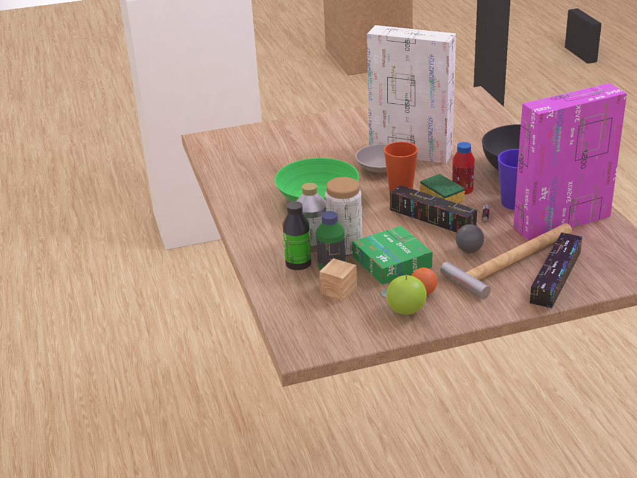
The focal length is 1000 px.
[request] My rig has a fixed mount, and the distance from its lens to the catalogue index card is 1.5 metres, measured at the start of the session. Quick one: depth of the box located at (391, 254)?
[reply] 1.92 metres
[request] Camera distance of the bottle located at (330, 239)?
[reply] 1.9 metres
